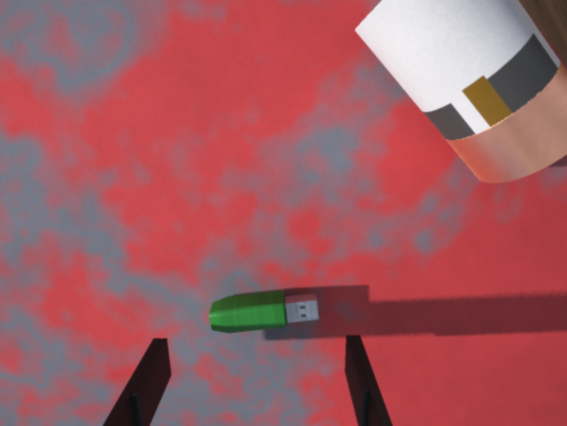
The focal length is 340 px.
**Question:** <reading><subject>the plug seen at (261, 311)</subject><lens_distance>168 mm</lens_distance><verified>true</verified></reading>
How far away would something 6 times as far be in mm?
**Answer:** That would be 1008 mm.

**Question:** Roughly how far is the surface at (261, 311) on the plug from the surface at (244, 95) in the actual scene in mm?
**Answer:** 103 mm

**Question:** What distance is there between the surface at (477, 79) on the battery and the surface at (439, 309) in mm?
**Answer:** 123 mm

